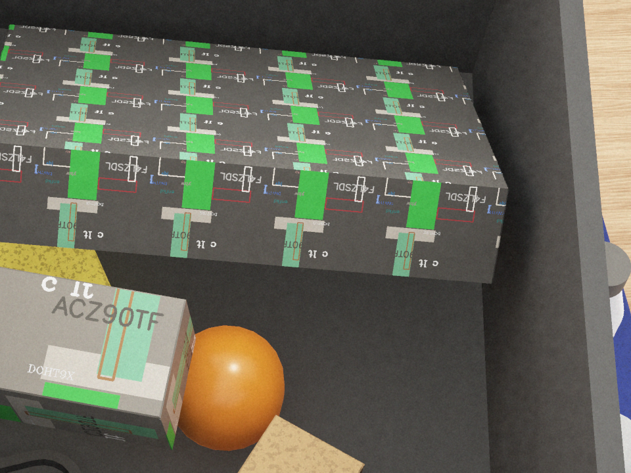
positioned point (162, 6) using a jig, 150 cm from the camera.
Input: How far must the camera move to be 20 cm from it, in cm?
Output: 130 cm
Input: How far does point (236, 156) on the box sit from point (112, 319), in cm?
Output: approx. 13.8 cm
